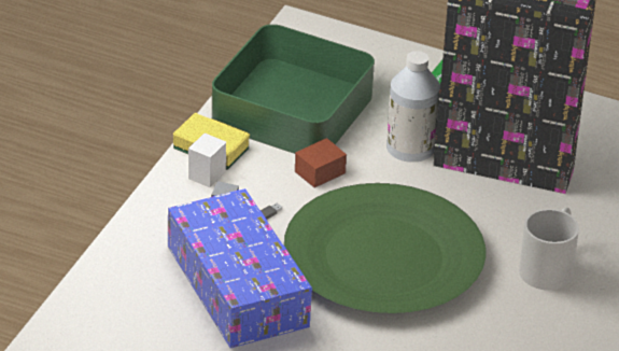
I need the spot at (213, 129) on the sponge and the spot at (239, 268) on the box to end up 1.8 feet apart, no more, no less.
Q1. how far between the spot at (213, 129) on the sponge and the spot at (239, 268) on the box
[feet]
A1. about 1.1 feet

